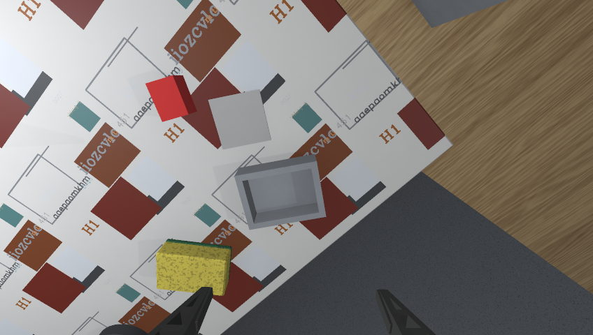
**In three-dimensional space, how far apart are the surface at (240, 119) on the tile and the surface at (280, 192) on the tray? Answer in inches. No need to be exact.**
roughly 4in

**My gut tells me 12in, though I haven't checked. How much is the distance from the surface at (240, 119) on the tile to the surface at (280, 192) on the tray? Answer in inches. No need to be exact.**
roughly 4in

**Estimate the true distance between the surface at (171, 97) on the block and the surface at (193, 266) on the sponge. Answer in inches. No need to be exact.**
roughly 8in

